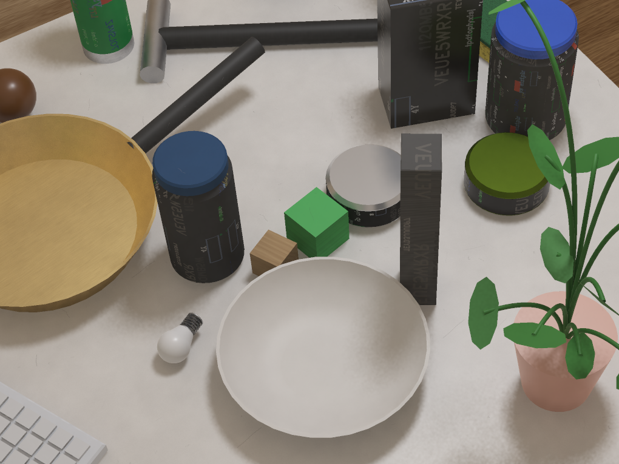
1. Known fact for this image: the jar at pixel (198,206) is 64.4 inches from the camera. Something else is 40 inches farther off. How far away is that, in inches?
104.4
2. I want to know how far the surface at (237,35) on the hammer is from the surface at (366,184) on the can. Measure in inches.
14.2
